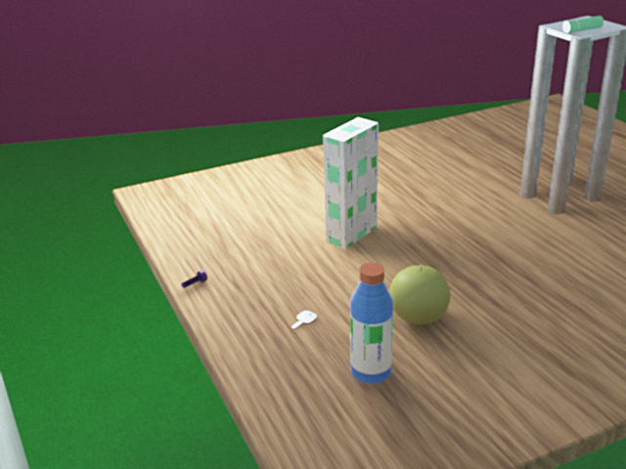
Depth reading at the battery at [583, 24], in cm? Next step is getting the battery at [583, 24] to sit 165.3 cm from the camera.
122.4

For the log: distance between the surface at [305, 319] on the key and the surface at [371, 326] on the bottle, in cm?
18.1

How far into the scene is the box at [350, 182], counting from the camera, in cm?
122.5

